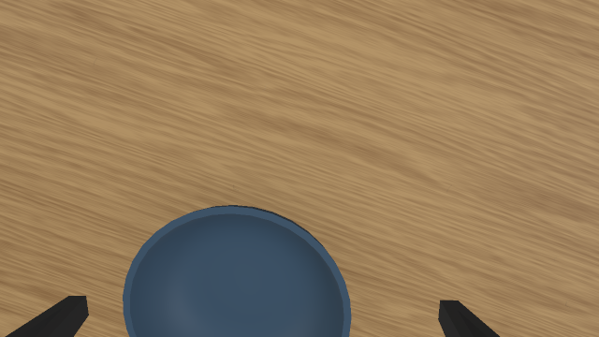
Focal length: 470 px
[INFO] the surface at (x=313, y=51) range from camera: 189 mm
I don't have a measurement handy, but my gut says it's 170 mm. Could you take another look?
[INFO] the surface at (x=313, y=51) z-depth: 189 mm
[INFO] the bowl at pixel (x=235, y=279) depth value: 213 mm
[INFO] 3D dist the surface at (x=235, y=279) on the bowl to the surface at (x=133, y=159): 70 mm
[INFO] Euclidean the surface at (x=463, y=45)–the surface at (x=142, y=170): 145 mm
